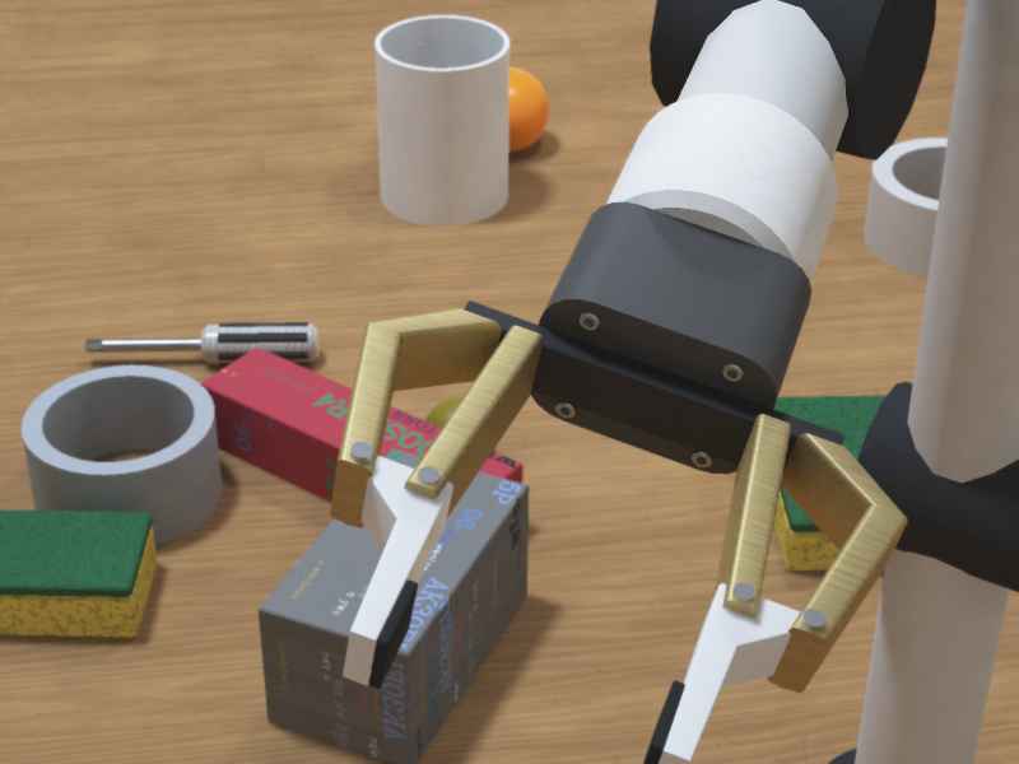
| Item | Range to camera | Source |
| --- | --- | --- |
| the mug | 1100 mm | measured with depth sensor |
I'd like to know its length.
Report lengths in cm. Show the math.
Depth ≈ 110.0 cm, as given
Endpoints: (442, 15), (442, 226)
Size in the image = 226 - 15 = 211 px
Focal length ≈ 1880 px
Actual size = depth · size in the image / focal length = 110.0 · 211 / 1880 = 12.3 cm
